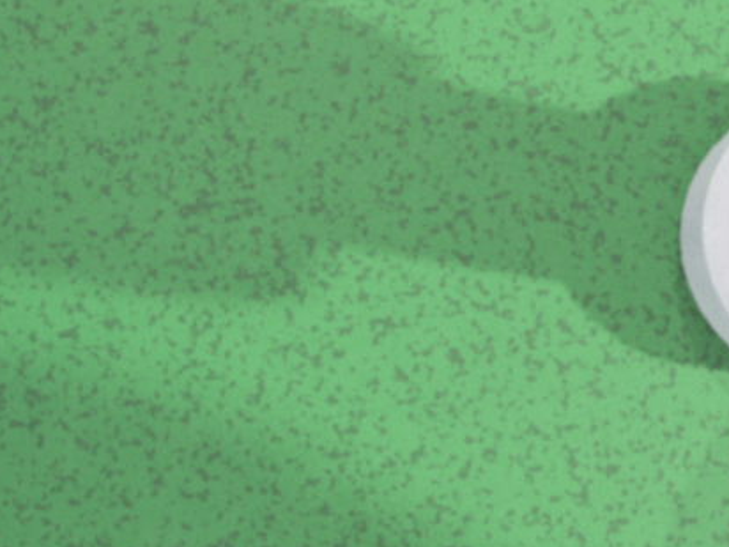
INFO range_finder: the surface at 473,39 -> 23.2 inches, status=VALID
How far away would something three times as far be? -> 69.6 inches
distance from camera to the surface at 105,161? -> Approximately 22.3 inches
